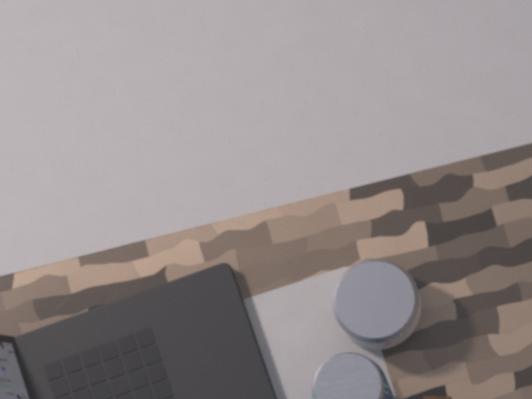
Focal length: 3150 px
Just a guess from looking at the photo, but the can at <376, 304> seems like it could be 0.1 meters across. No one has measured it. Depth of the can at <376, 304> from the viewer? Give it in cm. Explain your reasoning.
Physical size ≈ 8.4 cm
Edge pixels: (335, 318), (417, 290)
Size in pixels = √((417 - 335)² + (318 - 290)²) = 87 px
Depth = focal length × physical size / size in pixels = 3150 × 8.4 / 87 = 304.1 cm
